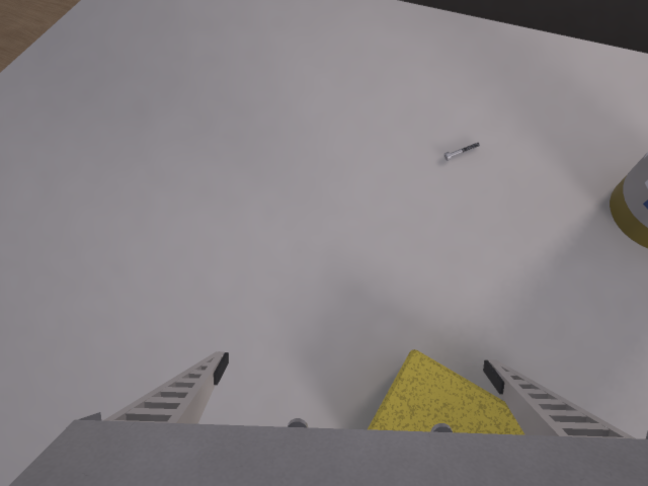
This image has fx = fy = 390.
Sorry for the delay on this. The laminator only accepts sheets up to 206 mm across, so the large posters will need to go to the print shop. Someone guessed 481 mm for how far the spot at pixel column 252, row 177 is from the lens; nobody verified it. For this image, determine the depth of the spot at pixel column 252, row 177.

275 mm, roughly.

